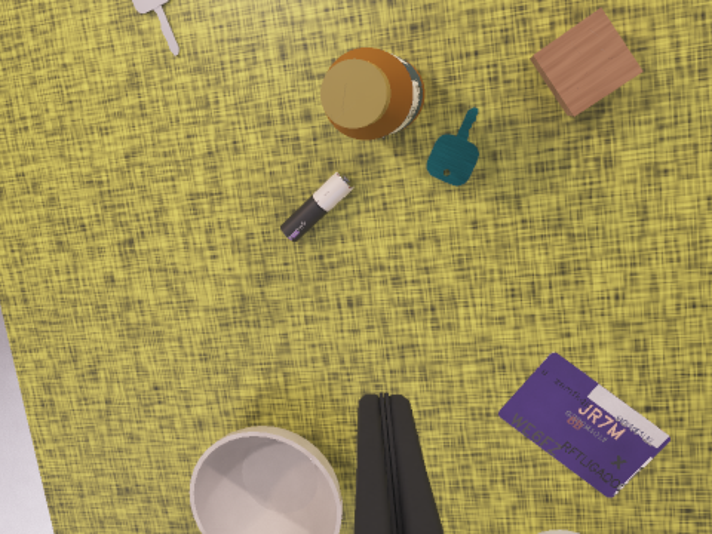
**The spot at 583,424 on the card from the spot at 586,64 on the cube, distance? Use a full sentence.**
Measured in 3D, the distance from the spot at 583,424 on the card to the spot at 586,64 on the cube is 21.3 centimeters.

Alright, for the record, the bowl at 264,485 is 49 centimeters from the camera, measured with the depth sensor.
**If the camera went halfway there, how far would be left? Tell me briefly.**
Going by the figure you gave, it's 24.5 centimeters.

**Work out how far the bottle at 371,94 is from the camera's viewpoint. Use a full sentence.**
Relative to the camera, the bottle at 371,94 sits at a depth of 31.8 centimeters.

